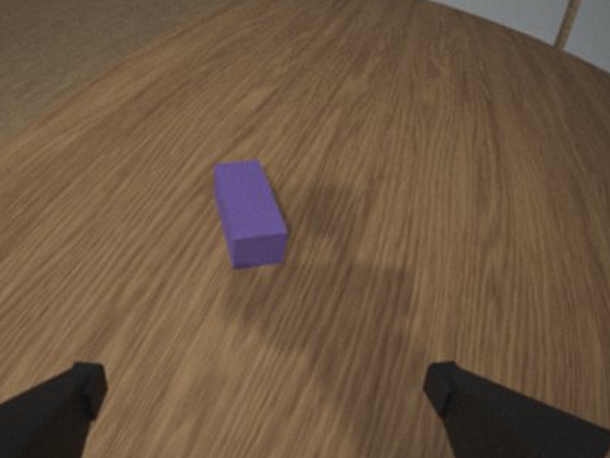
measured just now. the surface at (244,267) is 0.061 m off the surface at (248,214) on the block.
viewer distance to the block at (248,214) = 0.476 m
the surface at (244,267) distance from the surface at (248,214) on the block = 0.061 m
